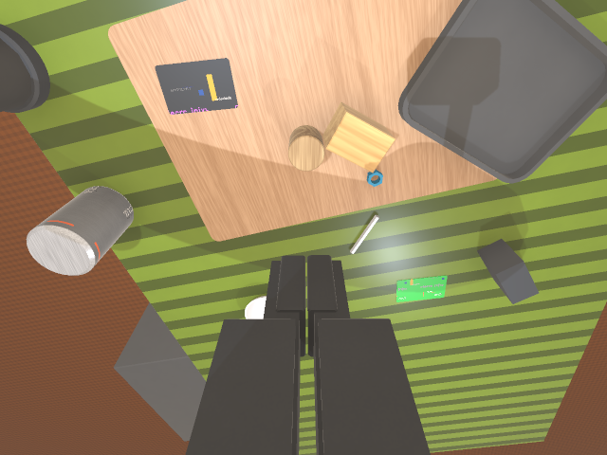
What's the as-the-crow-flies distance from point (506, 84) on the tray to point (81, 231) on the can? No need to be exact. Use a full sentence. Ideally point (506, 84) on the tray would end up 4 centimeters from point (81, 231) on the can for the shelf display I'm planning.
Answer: Measured in 3D, the distance from point (506, 84) on the tray to point (81, 231) on the can is 53 centimeters.
